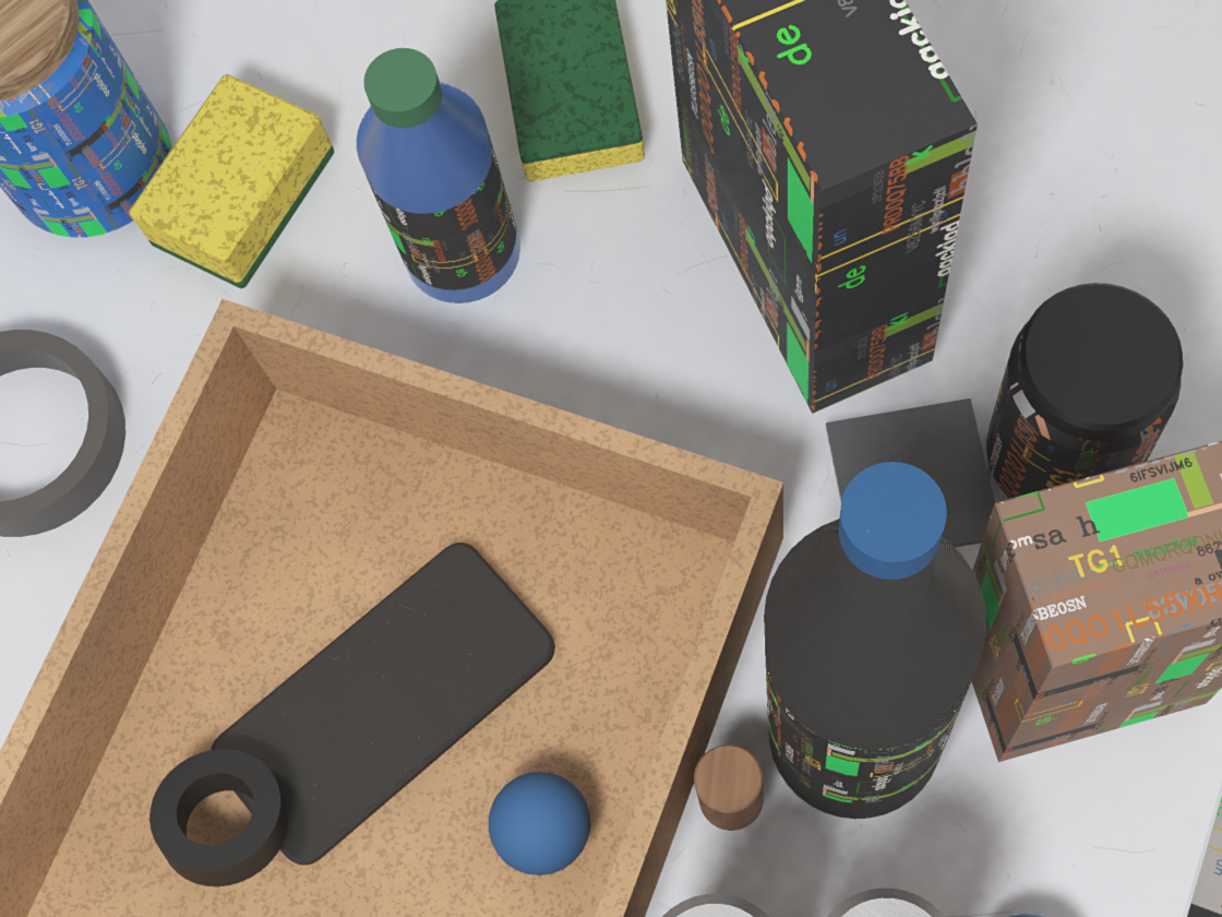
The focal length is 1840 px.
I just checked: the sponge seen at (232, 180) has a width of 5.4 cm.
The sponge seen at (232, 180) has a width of 5.4 cm.
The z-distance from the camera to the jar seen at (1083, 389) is 62.5 cm.
